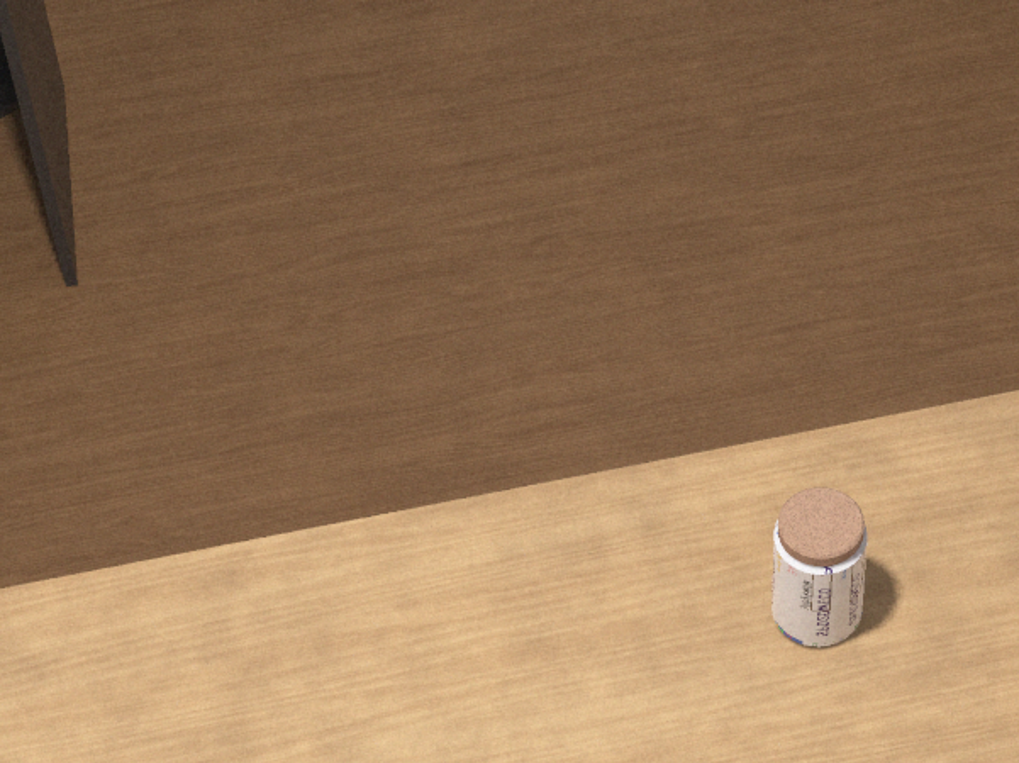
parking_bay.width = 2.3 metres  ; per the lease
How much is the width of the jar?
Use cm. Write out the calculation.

Depth ≈ 264.5 cm
Edge pixels: (774, 565), (864, 567)
Size in the image = sqrt((864 - 774)^2 + (567 - 565)^2) = 90 px
Focal length ≈ 3370 px
Real size = depth * size in the image / focal length = 264.5 * 90 / 3370 = 7.1 cm
